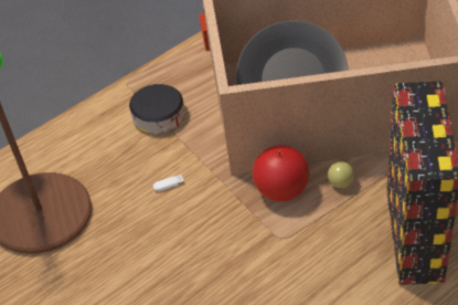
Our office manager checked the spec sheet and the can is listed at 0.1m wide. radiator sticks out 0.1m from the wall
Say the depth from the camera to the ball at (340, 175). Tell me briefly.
1.63m.
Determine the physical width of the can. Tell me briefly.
0.1m wide.
